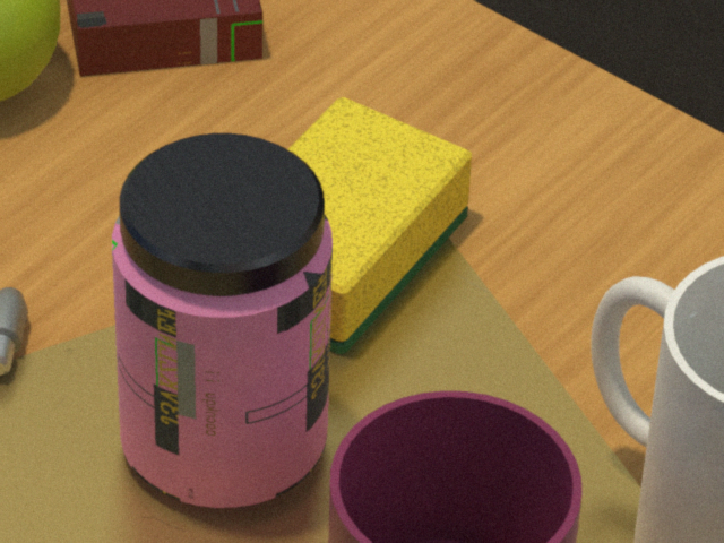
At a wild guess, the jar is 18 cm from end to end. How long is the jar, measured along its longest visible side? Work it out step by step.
Depth ≈ 104.7 cm
Opposite edges: (222, 134), (222, 507)
Span in pixels = 507 - 134 = 373 px
Focal length ≈ 2980 px
Physical span = depth * span in pixels / focal length = 104.7 * 373 / 2980 = 13.1 cm
